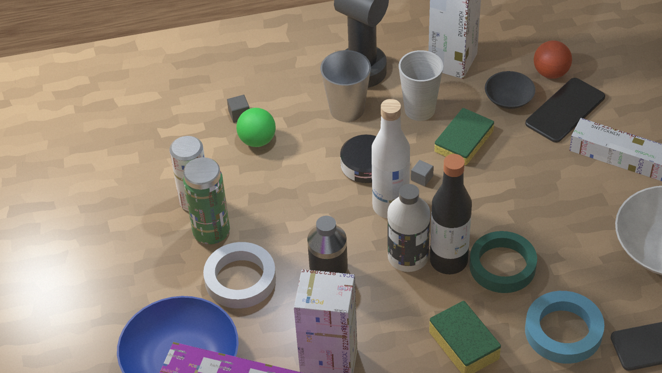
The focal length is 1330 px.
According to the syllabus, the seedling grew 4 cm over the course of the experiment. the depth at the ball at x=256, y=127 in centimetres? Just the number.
222
